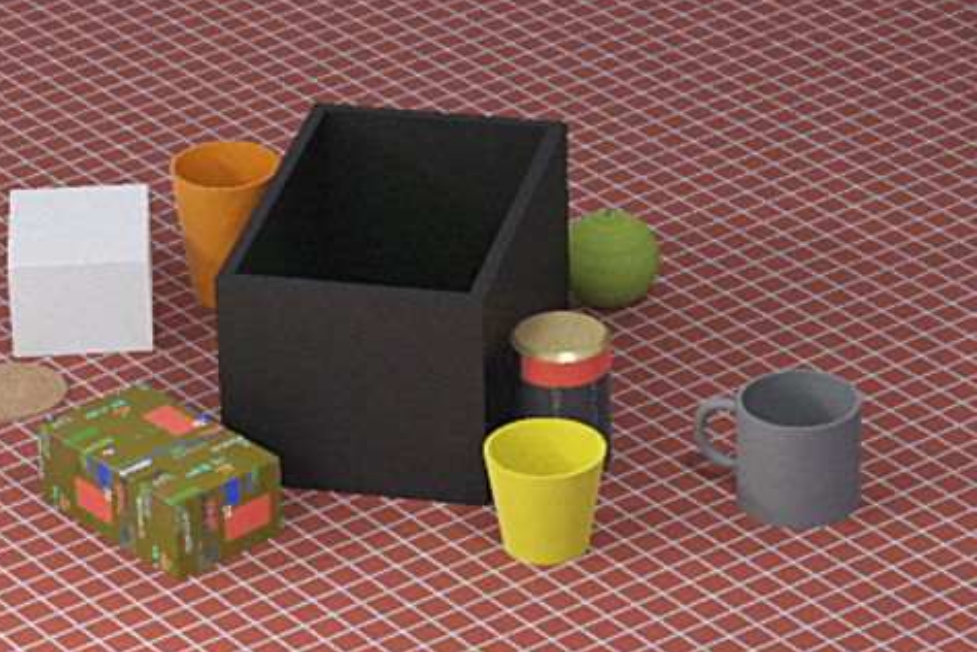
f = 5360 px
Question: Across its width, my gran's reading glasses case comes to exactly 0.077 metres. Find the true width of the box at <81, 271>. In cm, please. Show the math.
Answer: Distance from the camera ≈ 413.4 cm
Edge pixels: (8, 274), (150, 267)
Span in the image = √((150 − 8)² + (274 − 267)²) = 142 px
Real span = distance from the camera × span in the image / focal length = 413.4 × 142 / 5360 = 11.0 cm
